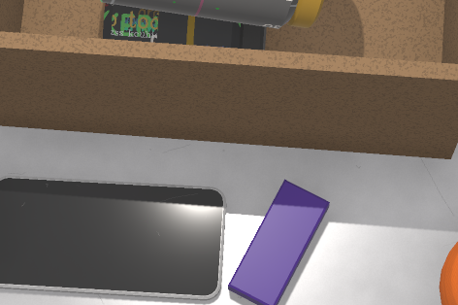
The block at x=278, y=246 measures 0.034m across.
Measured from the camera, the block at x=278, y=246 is 1.099m away.
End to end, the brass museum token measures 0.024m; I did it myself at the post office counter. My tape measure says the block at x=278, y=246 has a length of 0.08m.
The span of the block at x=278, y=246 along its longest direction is 0.08m.
